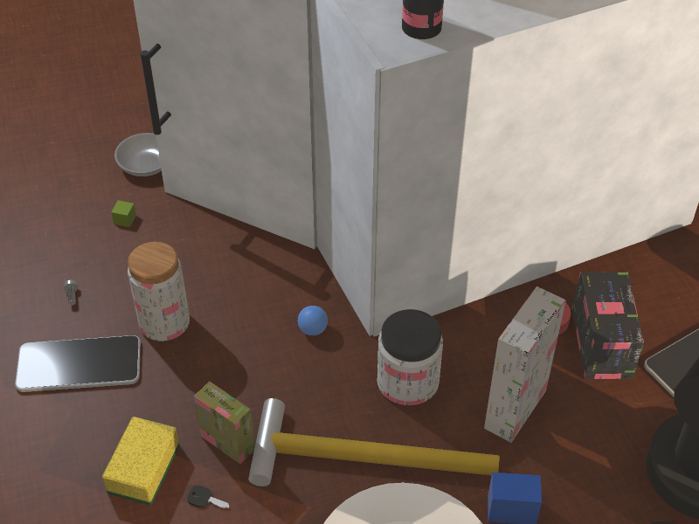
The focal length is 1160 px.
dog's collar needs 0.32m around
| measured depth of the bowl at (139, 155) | 1.78m |
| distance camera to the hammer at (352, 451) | 1.4m |
